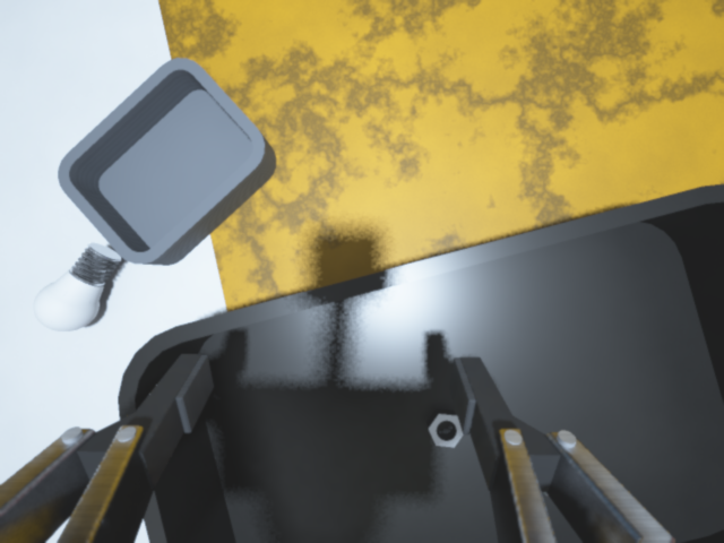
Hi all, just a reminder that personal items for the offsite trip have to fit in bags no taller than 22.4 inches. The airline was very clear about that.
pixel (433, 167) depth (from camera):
8.1 inches.
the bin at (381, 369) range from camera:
7.9 inches.
